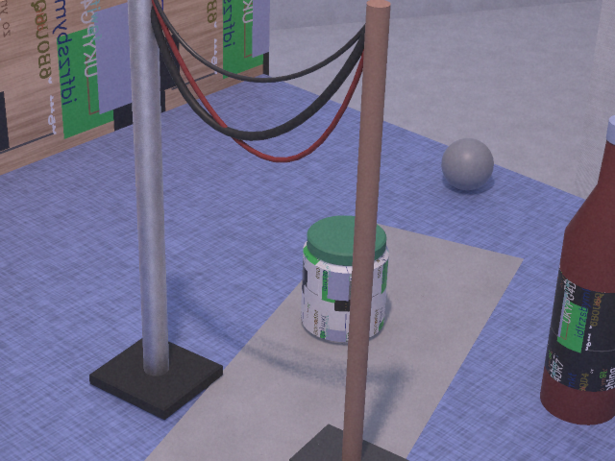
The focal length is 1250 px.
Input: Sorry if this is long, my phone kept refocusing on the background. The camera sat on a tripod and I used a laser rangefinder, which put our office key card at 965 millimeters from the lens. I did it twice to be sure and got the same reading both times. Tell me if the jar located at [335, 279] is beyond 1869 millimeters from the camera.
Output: no
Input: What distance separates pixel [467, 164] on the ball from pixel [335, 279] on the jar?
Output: 376 millimeters
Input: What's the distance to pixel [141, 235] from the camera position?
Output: 1140 millimeters
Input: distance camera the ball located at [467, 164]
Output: 1562 millimeters
